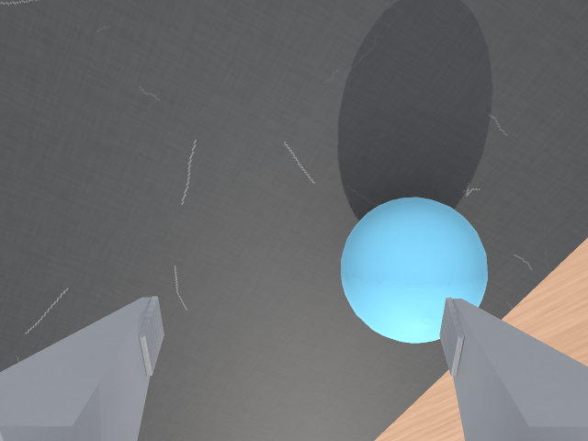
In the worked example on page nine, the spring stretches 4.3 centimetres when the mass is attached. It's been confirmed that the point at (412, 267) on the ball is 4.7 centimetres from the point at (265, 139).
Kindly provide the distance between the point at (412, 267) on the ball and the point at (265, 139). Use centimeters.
4.7 centimetres
